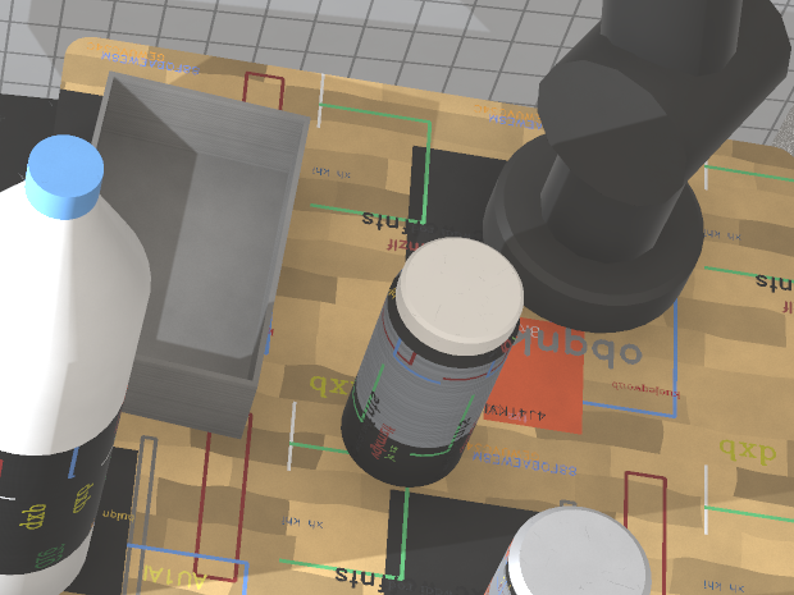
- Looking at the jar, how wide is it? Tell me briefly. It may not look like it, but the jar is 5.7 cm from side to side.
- The width of the jar is 5.7 cm.
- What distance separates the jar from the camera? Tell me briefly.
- The jar sits 121.2 cm from the camera.
